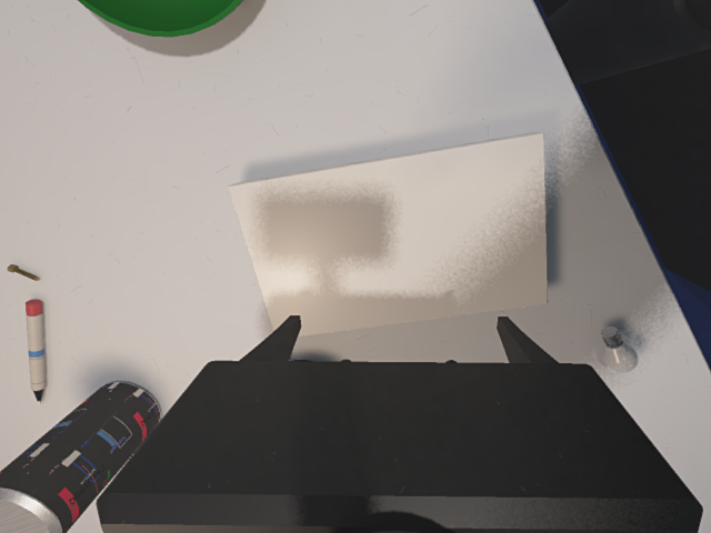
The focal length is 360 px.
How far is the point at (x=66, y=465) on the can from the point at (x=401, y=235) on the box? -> 31 centimetres
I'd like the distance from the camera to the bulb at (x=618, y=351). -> 29 centimetres
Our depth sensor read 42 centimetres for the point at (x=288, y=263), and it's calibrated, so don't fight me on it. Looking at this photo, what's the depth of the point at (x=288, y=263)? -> 42 centimetres
